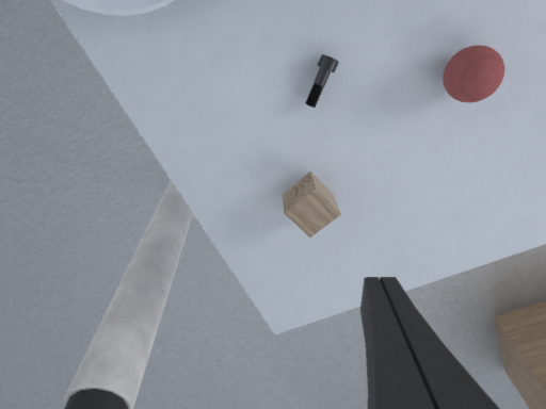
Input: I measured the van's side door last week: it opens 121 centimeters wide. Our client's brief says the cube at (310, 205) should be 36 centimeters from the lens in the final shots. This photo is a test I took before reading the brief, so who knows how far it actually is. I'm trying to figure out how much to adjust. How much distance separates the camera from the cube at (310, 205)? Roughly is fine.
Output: That's 32 centimeters.
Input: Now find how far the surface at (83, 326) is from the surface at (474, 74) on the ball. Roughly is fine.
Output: Looks like 146 centimeters.
